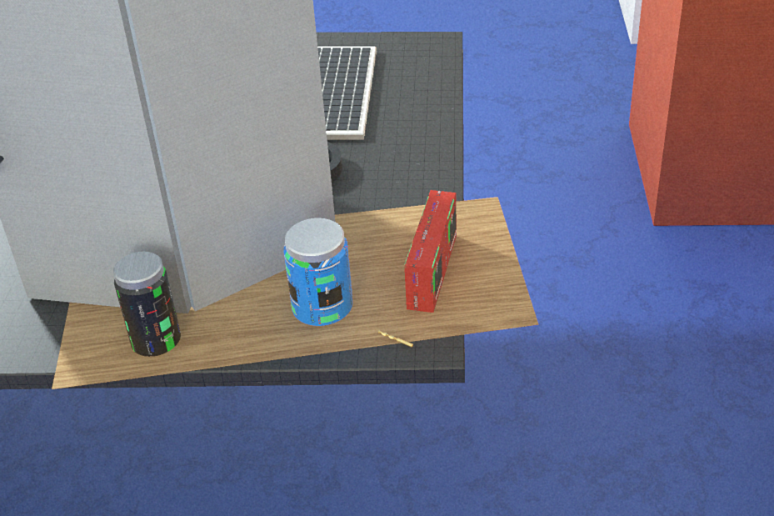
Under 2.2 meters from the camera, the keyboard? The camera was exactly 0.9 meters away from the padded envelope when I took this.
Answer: yes
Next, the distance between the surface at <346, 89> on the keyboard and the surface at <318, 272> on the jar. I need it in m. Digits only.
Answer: 0.6
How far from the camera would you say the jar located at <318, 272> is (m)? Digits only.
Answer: 1.3
